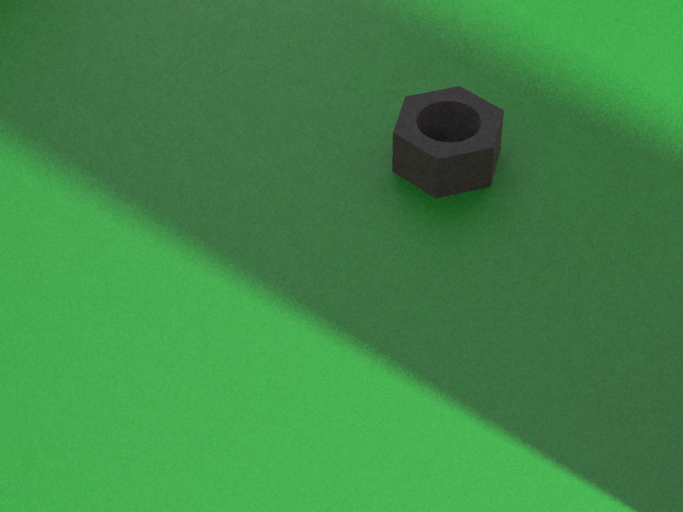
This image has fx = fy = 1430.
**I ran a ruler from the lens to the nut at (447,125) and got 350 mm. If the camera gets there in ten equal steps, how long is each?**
35 mm

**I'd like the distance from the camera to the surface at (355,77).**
372 mm

